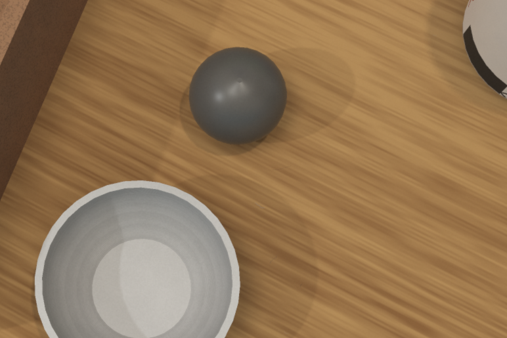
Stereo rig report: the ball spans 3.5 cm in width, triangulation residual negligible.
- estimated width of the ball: 3.5 cm
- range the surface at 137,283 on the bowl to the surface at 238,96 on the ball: 7.9 cm
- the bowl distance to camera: 32.7 cm
